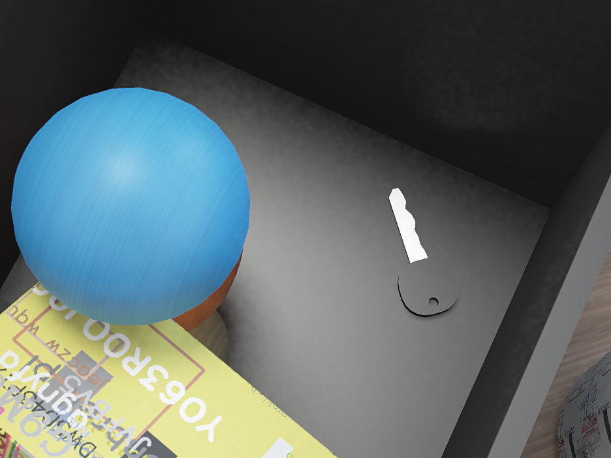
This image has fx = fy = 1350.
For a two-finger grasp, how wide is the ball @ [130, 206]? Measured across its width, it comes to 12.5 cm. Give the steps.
True span = 12.5 cm (given)
No estimate is needed, so the answer is 12.5 cm.
